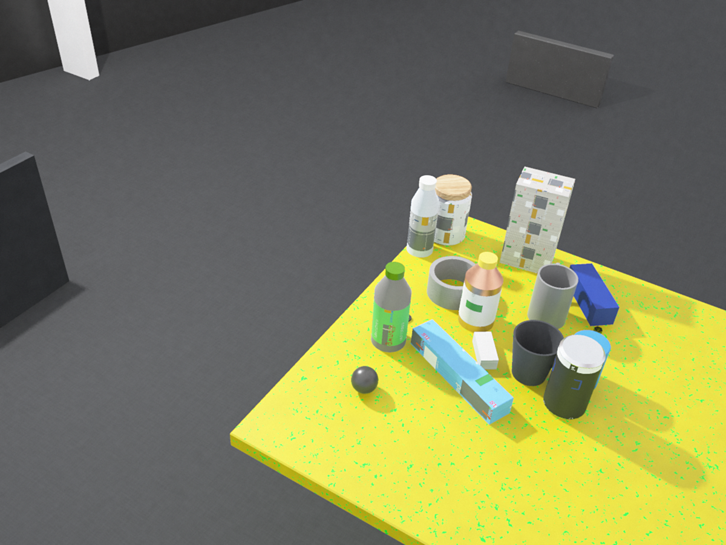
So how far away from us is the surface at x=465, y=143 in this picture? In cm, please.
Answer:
306.1
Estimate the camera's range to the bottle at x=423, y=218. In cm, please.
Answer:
132.7
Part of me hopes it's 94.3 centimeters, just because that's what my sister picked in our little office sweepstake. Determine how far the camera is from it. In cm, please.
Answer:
132.7
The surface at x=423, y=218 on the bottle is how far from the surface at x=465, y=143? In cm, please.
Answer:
182.1
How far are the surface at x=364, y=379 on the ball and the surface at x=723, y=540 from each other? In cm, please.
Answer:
52.8
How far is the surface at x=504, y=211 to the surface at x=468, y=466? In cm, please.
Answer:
177.3
